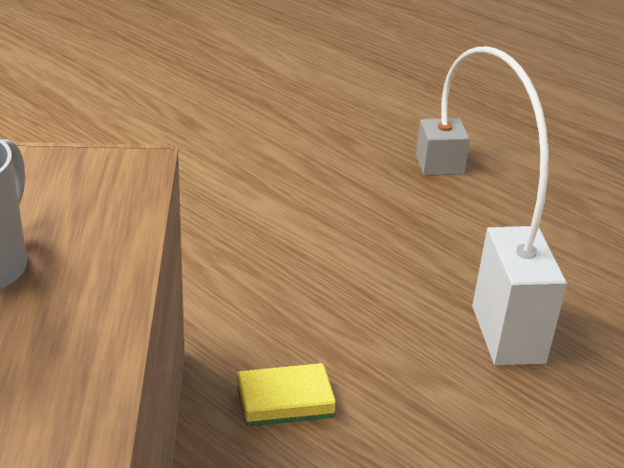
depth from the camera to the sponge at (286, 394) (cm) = 109.2
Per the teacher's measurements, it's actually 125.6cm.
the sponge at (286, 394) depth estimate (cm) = 125.6
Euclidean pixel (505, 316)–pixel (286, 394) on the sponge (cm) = 28.8
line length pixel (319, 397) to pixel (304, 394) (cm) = 1.9
